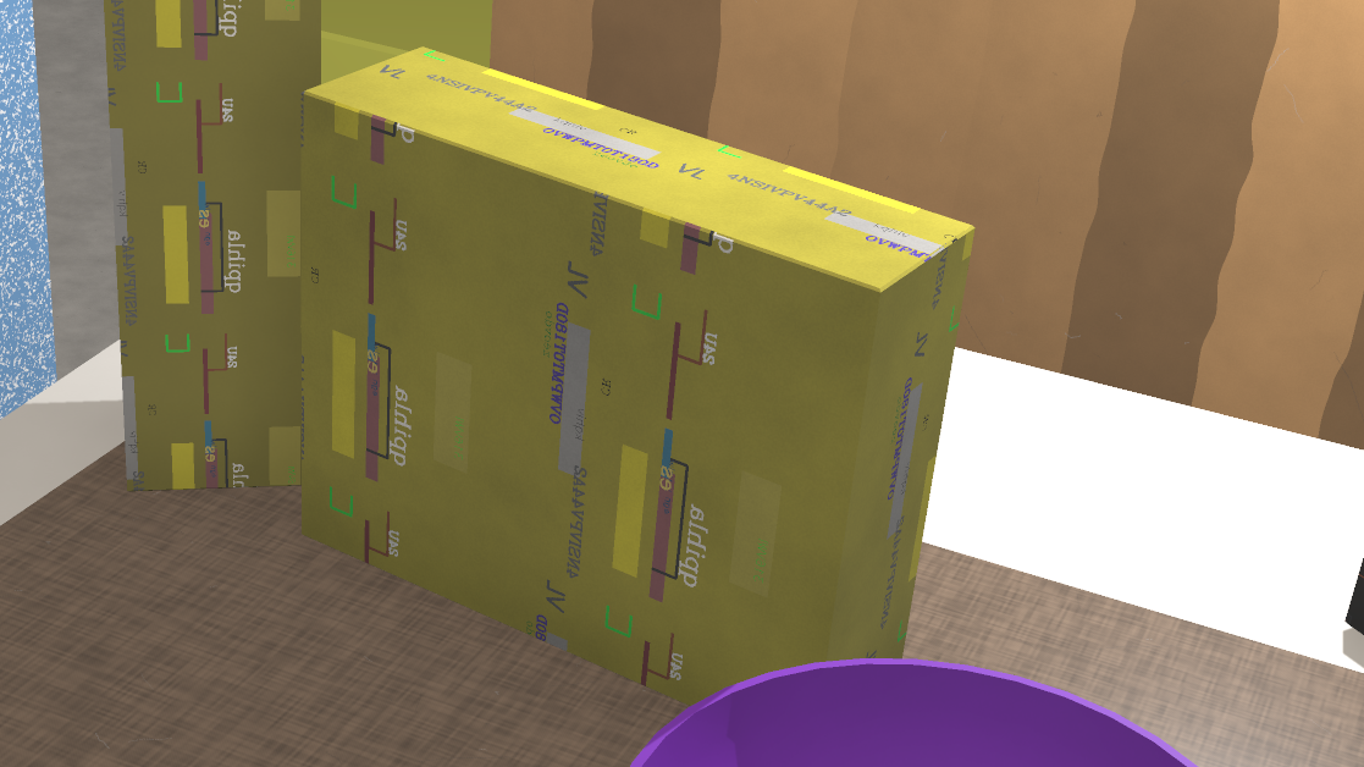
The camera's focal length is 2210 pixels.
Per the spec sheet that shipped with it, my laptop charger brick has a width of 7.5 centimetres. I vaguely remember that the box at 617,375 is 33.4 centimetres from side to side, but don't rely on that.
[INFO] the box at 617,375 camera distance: 67.7 centimetres.
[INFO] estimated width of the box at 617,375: 21.8 centimetres.
